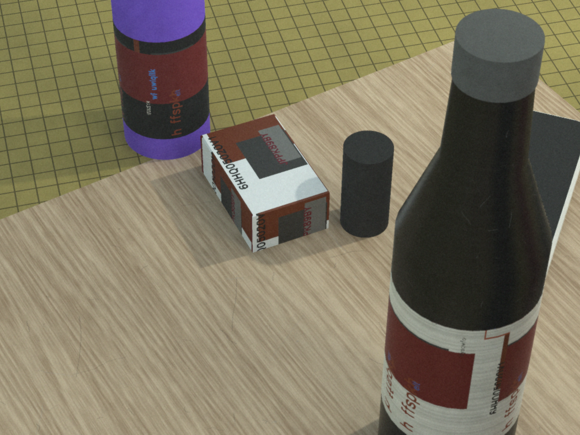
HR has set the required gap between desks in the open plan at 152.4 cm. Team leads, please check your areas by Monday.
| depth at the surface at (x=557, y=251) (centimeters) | 72 |
